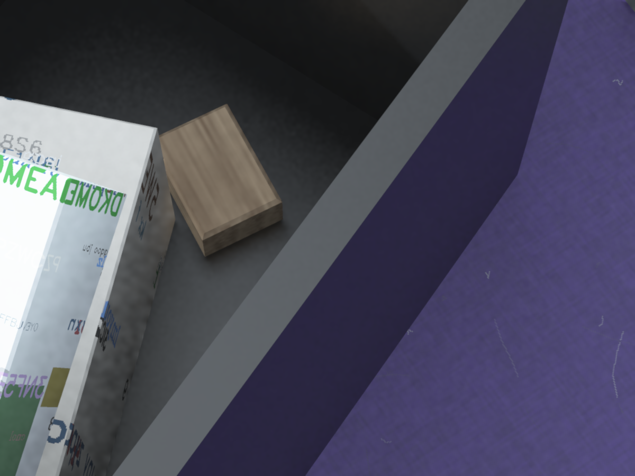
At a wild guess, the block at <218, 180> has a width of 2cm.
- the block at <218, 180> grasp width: 3cm.
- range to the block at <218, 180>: 55cm.
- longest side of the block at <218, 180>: 4cm.
